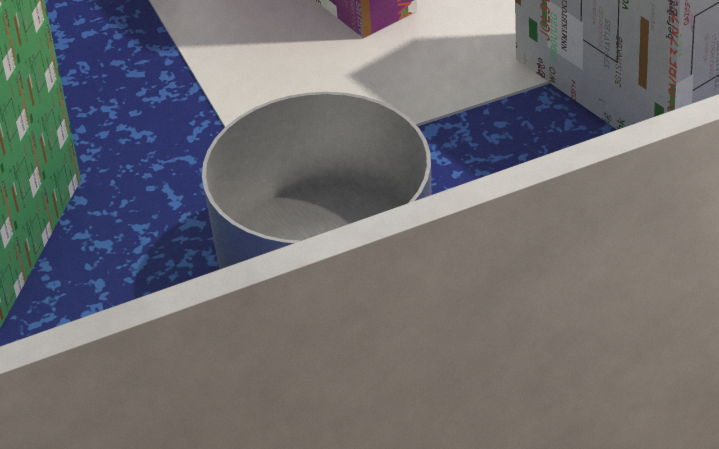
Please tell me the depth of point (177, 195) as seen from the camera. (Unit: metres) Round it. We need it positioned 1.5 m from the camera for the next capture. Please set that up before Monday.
1.7 m
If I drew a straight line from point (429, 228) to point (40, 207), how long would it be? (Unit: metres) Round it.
0.5 m
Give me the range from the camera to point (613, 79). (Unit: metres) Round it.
1.7 m
